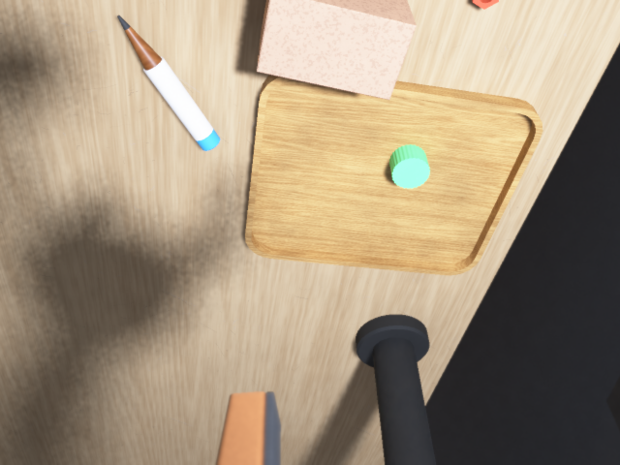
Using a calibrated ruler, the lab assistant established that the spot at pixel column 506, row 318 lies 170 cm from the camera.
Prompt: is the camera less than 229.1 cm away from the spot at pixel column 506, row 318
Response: yes

